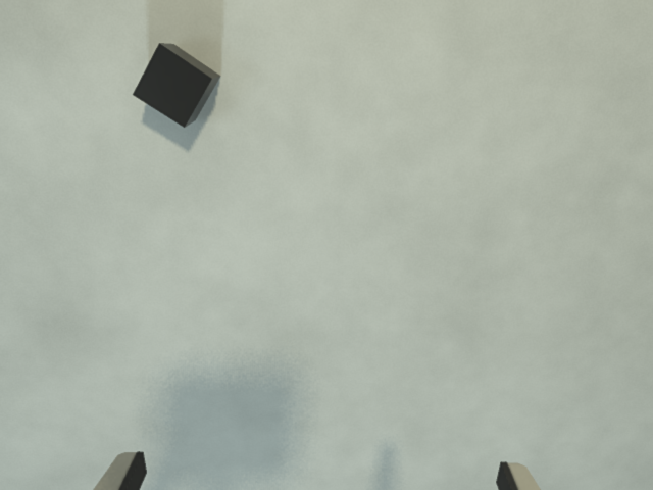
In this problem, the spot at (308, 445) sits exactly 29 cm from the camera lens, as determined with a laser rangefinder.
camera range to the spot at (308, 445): 29 cm.
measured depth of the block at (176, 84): 18.8 cm.
